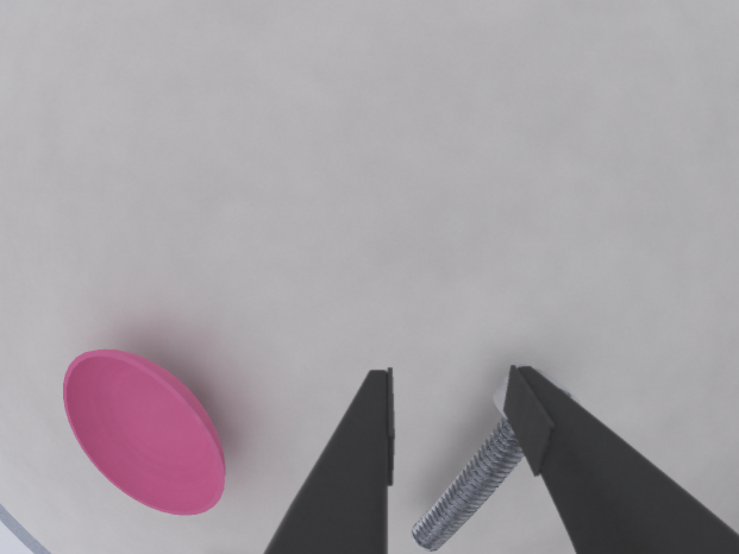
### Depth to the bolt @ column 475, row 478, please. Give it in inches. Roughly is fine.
6 inches

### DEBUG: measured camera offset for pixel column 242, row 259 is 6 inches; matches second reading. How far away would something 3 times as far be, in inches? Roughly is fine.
18 inches

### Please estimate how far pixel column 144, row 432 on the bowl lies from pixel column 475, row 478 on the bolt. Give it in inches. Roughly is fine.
7 inches

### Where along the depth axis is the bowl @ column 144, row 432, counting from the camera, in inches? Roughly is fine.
7 inches

